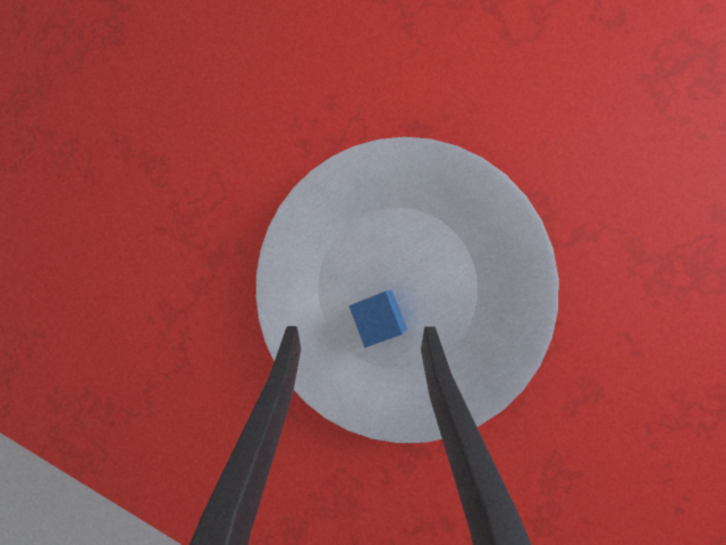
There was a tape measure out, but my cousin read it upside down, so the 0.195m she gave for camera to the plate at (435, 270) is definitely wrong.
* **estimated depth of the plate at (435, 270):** 0.216m.
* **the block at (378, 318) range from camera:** 0.202m.
